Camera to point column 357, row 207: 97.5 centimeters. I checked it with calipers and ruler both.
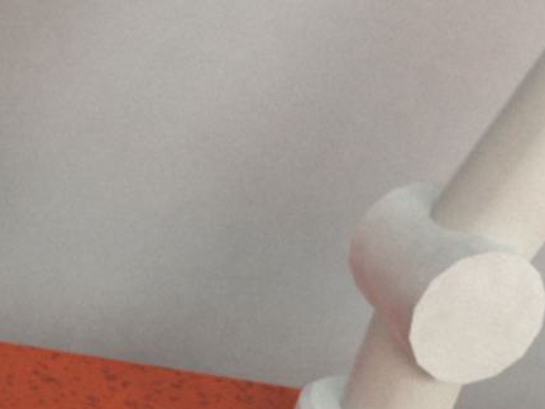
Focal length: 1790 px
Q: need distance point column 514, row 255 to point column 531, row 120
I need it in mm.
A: 53
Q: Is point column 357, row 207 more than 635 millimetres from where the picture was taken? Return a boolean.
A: True
